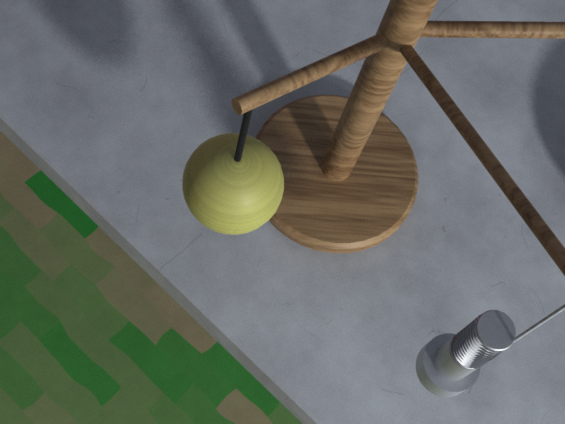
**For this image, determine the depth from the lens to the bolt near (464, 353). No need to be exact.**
Roughly 42 cm

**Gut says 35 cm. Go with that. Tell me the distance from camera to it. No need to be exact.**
Roughly 42 cm

